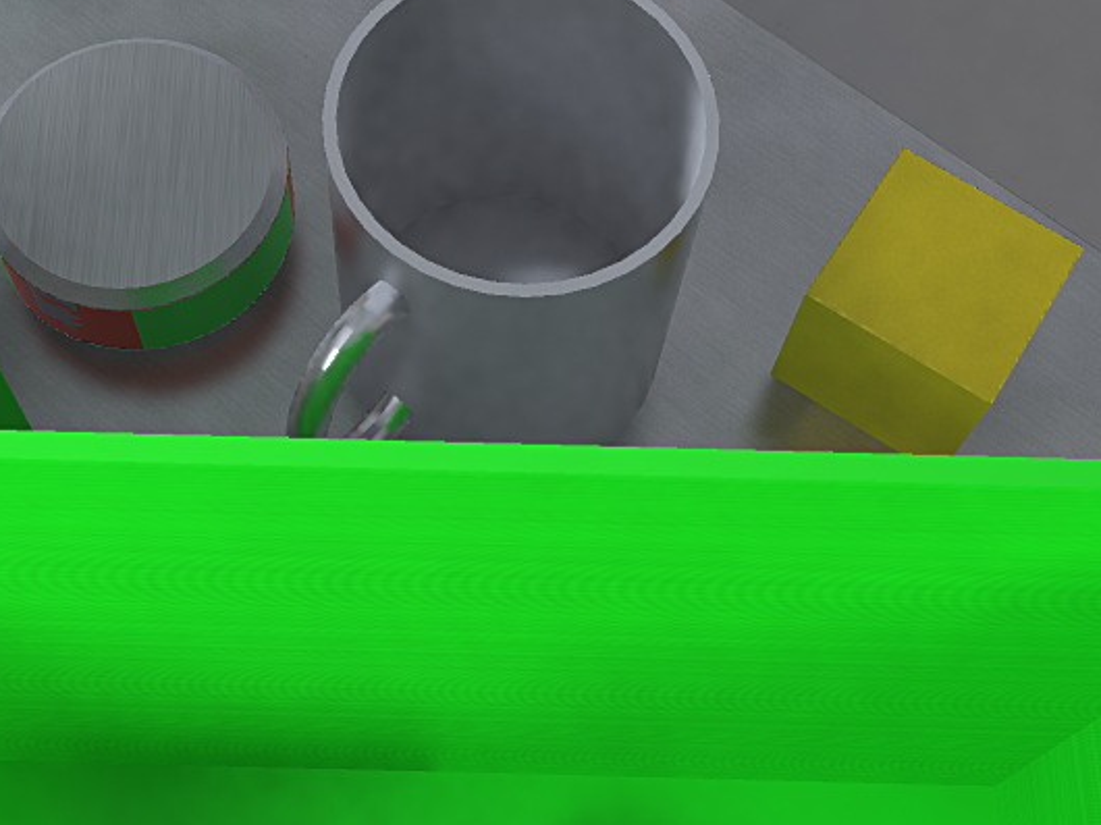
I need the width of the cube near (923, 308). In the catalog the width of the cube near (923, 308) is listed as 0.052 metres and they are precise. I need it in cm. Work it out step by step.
Real span ≈ 5.2 cm (your figure)
There's nothing to calculate: the width is 5.2 cm.
